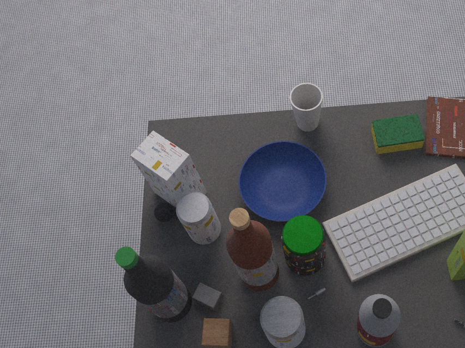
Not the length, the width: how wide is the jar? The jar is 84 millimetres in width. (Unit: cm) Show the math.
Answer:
Physical size = 8.4 cm (as stated)
There's nothing to calculate: the width is 8.4 cm.
